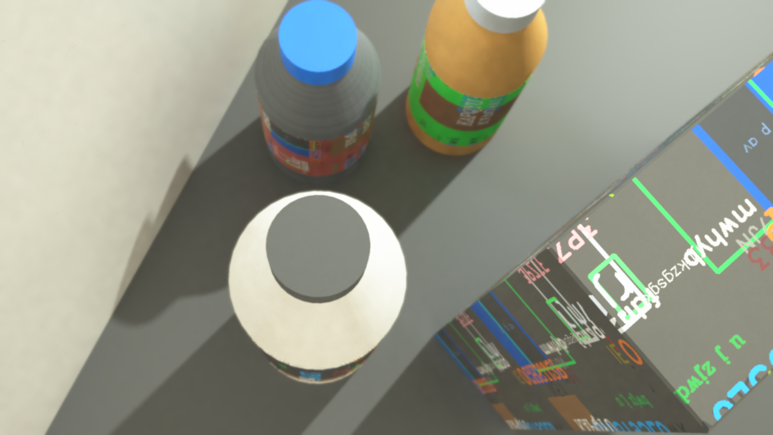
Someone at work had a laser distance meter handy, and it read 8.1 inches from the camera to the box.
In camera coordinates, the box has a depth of 8.1 inches.
